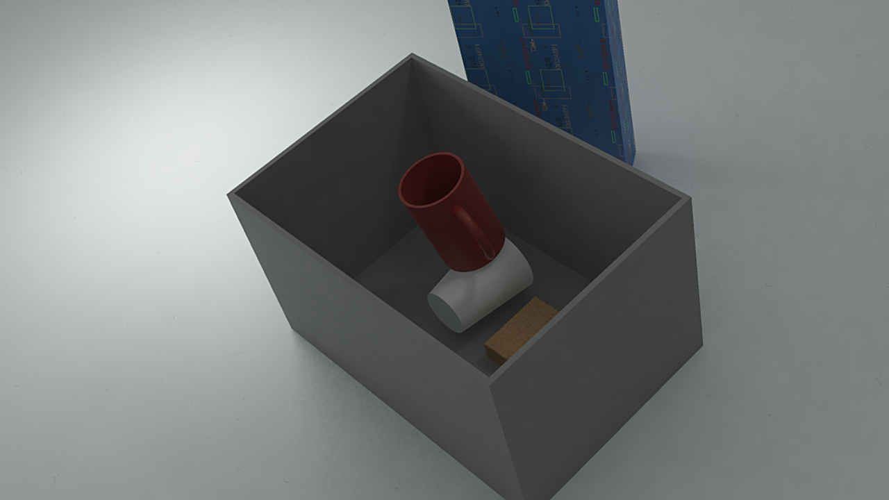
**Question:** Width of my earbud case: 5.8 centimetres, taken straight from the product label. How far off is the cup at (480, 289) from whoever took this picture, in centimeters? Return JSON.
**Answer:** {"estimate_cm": 124.3}

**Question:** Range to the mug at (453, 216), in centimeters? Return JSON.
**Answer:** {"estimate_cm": 118.5}

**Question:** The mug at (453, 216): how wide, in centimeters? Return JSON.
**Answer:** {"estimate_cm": 7.1}

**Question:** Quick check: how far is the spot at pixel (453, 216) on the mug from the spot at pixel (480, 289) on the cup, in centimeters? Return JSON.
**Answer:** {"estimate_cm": 9.8}

